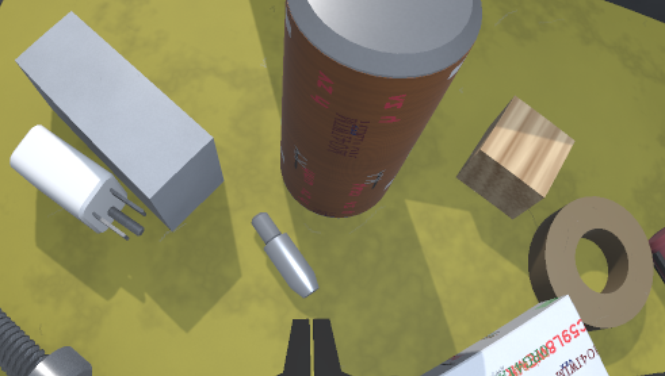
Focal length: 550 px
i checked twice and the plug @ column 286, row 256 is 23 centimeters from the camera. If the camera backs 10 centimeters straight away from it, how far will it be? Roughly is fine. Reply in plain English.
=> That would be 33 centimeters.
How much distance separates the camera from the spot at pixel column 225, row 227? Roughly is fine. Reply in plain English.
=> That's 24 centimeters.
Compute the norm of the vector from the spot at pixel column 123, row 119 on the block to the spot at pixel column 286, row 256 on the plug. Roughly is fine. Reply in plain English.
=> I get 9 centimeters.
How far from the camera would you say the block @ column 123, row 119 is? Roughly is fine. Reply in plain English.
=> It's 20 centimeters away.
